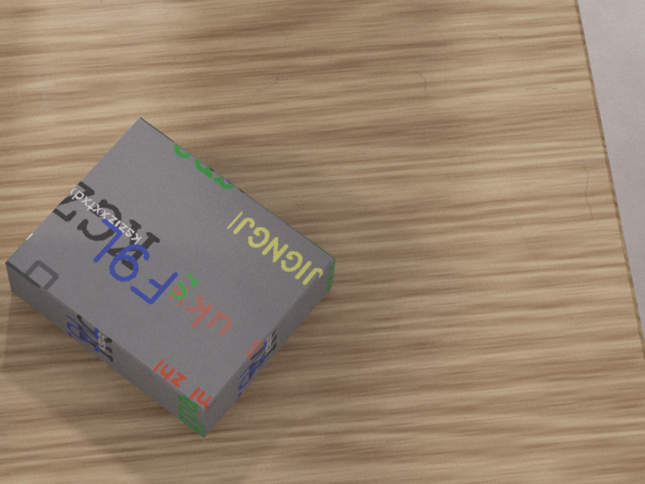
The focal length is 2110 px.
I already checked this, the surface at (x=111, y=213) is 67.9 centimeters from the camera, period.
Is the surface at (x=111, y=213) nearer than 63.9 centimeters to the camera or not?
no
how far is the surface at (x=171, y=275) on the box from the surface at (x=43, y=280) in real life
4 centimeters
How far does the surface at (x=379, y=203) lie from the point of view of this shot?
71.3 centimeters
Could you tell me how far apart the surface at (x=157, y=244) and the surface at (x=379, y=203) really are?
8.3 centimeters
